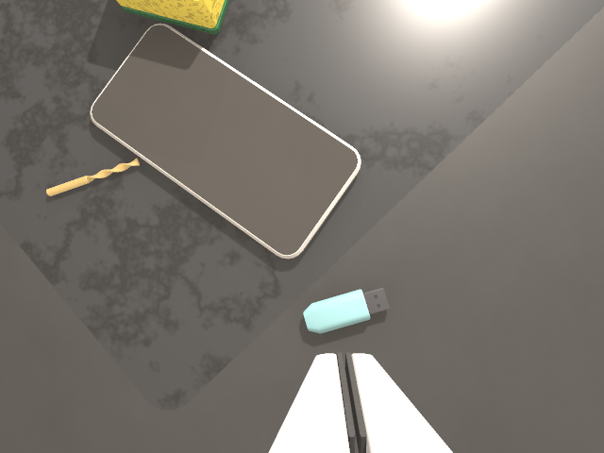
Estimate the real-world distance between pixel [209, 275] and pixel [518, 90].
21.2 centimeters
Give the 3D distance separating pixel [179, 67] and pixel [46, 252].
14.1 centimeters
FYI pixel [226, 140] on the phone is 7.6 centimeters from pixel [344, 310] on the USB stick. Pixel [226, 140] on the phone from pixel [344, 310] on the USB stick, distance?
7.6 centimeters
